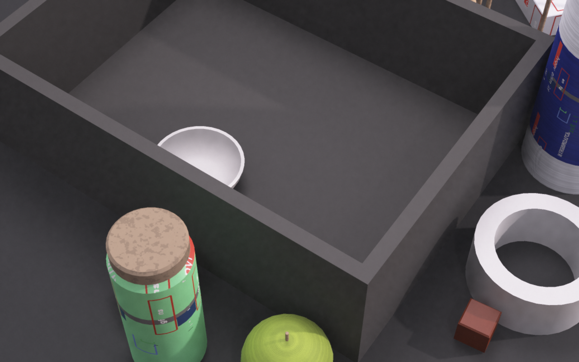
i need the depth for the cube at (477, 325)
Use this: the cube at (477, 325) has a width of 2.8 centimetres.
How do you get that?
Actual size = 2.8 cm (from the question)
Edges: (461, 317), (493, 332)
Apparent size = sqrt((493 - 461)**2 + (332 - 317)**2) = 35 px
Focal length ~ 940 px
Distance = focal length * actual size / apparent size = 940 * 2.8 / 35 = 75.2 cm
